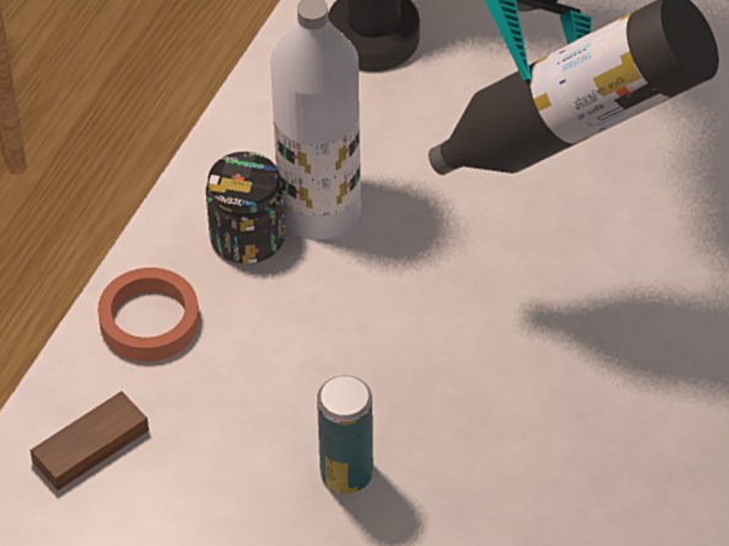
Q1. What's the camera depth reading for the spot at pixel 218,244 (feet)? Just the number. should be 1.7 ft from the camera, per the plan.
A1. 10

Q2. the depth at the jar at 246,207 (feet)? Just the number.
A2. 9.8

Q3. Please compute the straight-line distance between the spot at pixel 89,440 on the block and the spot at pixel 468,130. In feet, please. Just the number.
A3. 1.6

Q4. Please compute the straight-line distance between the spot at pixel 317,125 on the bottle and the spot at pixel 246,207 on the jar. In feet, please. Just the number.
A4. 0.4

